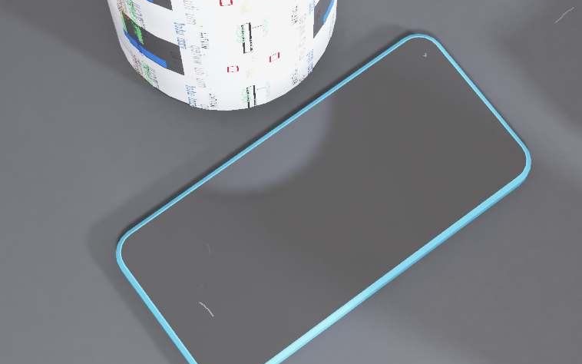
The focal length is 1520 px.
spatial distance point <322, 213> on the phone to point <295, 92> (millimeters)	53
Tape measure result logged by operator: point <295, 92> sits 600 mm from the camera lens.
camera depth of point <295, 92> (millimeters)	600
